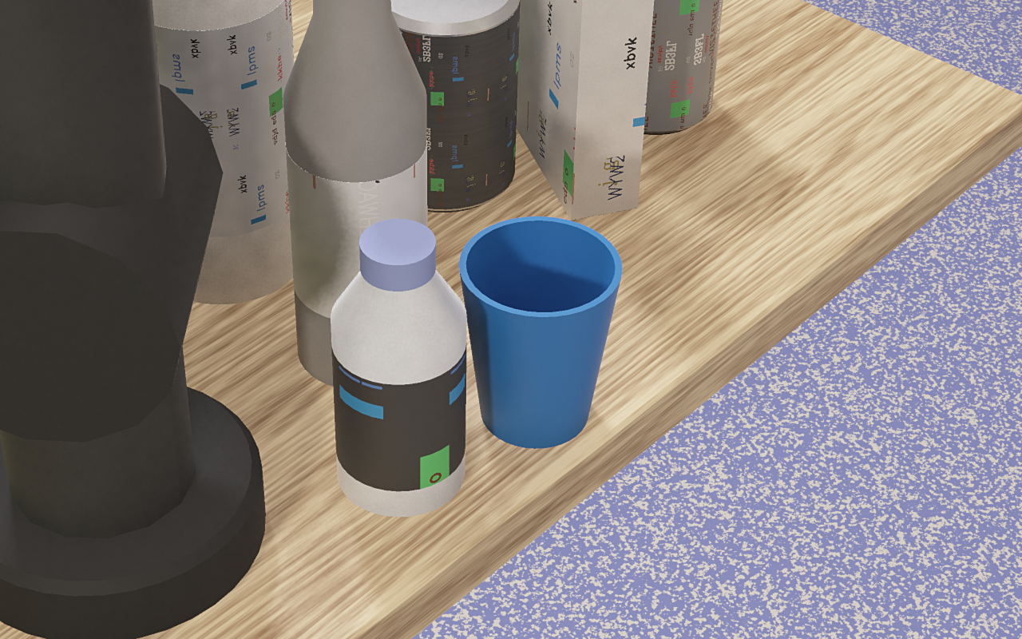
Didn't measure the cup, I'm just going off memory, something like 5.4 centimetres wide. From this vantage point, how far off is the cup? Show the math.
Physical size: about 6.0 cm
Edge pixels: (470, 342), (610, 321)
Size in the image = sqrt((610 - 470)^2 + (342 - 321)^2) = 142 px
Focal length: about 2020 px
Distance from the camera = focal length * physical size / size in the image = 2020 * 6.0 / 142 = 85.4 cm
